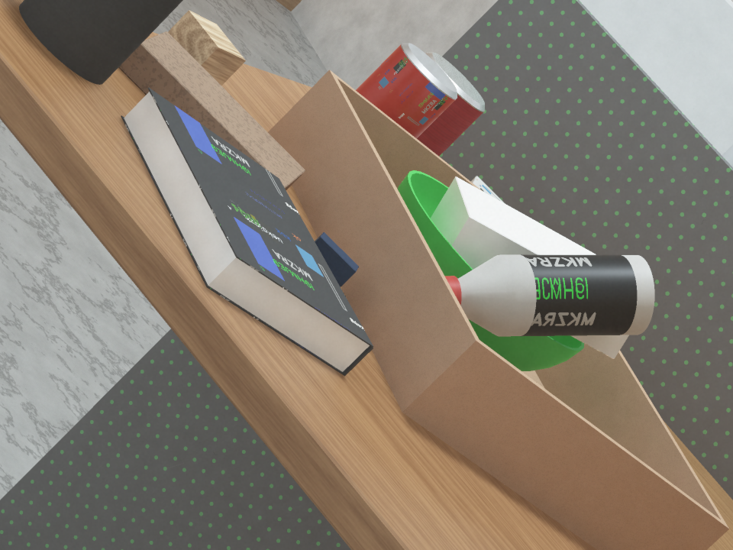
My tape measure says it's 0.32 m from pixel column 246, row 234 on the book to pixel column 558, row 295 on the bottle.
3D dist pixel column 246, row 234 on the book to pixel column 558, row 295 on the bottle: 0.32 m
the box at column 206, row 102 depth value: 2.31 m
